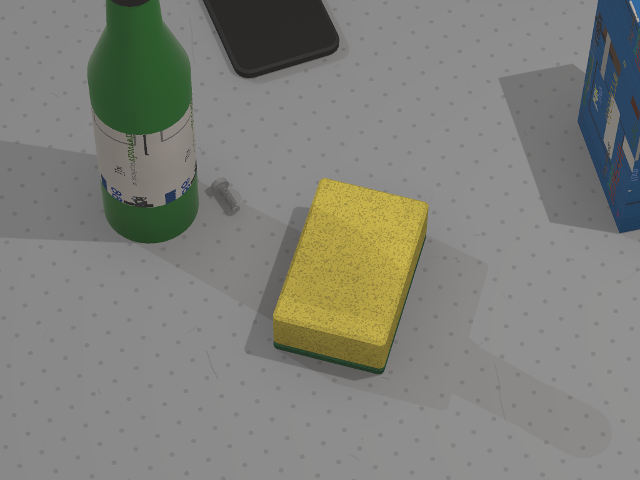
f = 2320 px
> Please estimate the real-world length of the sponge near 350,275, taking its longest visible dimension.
Approximately 0.11 m.
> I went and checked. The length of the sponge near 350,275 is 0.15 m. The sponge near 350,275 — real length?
It's 0.15 m long.
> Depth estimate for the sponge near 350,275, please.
That's 1.87 m.
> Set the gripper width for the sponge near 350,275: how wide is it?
0.1 m
